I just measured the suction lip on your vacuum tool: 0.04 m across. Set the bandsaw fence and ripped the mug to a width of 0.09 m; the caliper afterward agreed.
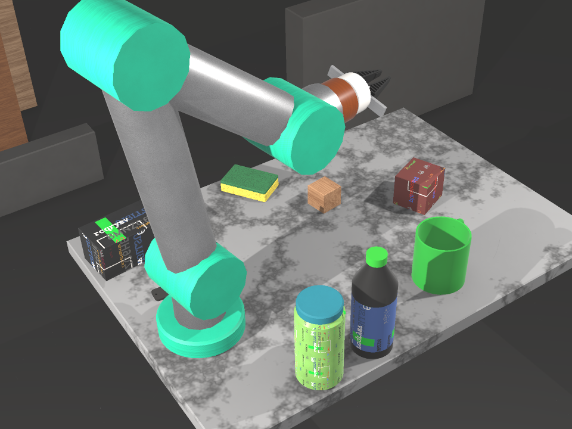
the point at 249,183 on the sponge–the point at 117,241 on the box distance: 0.32 m
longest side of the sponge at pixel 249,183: 0.11 m
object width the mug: 0.09 m
